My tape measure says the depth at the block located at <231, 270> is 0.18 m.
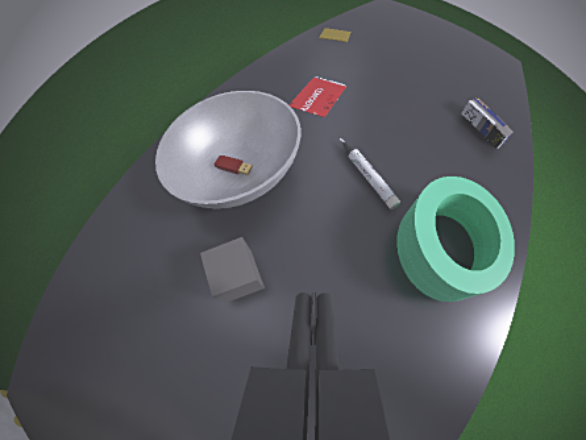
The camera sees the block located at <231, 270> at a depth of 0.18 m.
